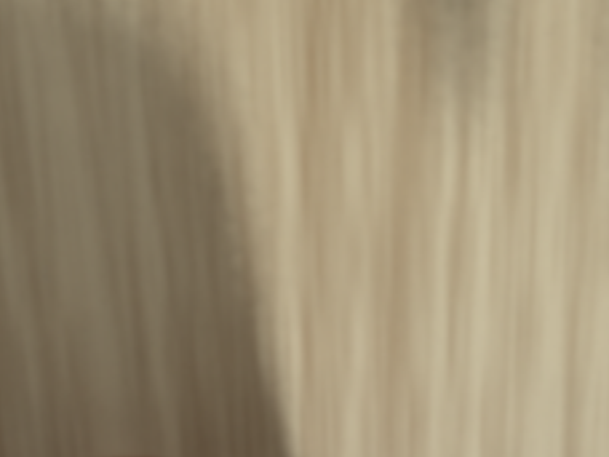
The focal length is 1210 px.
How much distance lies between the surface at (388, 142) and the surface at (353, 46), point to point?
1.1 cm

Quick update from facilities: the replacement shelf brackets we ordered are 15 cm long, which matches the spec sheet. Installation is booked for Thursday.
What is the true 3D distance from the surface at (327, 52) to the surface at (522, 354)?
4.3 cm

